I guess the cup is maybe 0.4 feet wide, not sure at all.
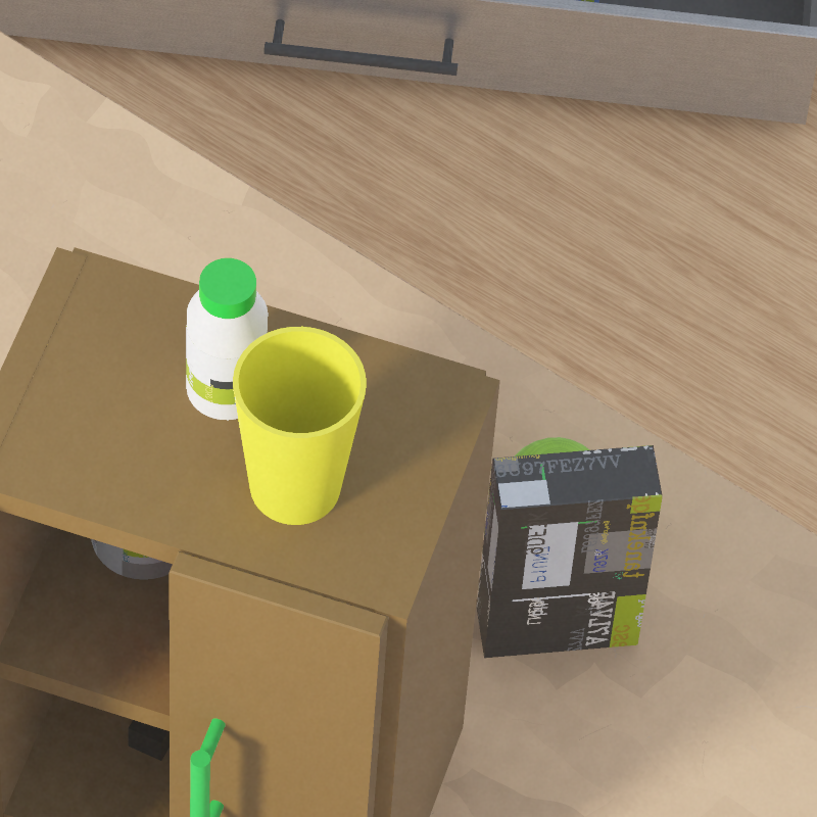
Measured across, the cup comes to 0.2 feet.
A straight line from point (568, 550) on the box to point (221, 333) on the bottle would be 1.3 feet long.
